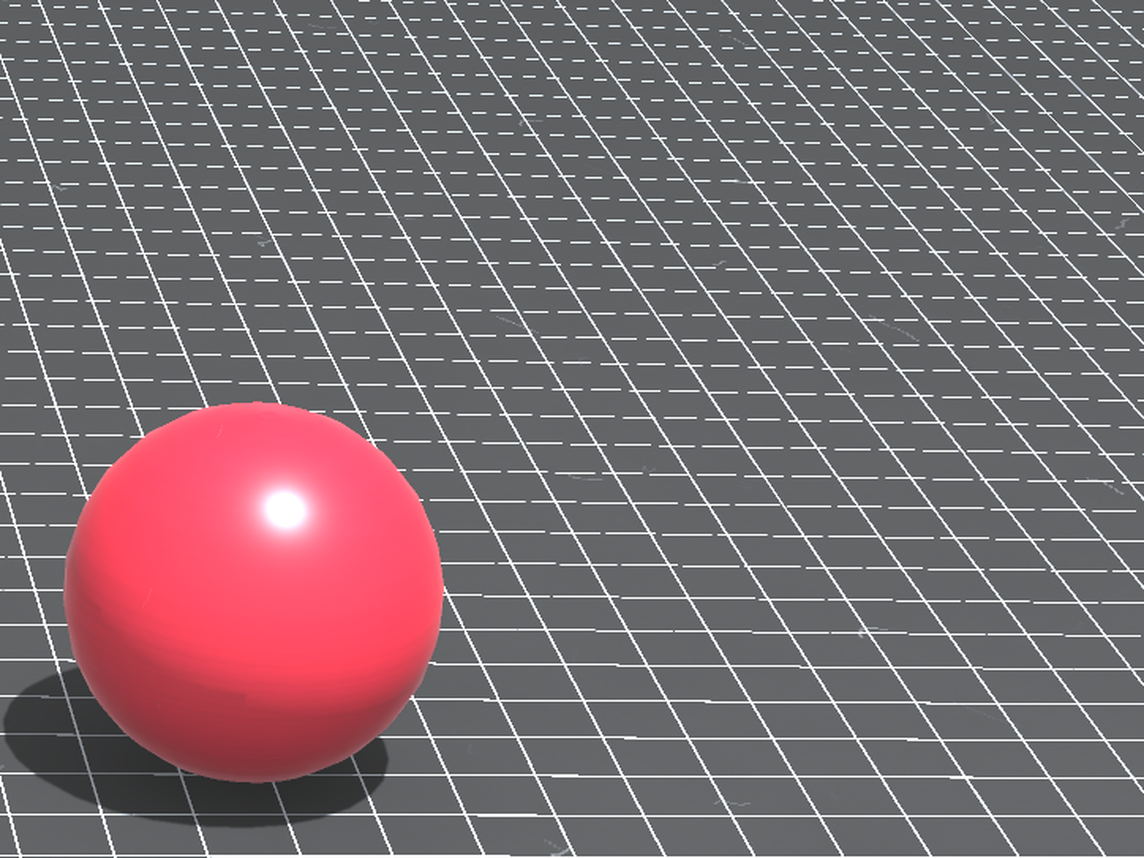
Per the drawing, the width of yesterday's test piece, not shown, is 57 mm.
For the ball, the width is 56 mm.
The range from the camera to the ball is 697 mm.
